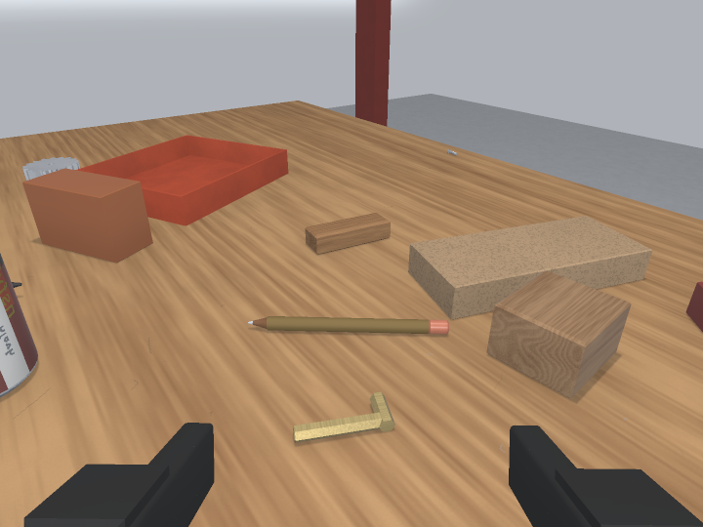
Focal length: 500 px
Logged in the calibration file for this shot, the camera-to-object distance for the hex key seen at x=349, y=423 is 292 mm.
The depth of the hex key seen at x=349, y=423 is 292 mm.
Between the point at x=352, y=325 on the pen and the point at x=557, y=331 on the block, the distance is 144 mm.
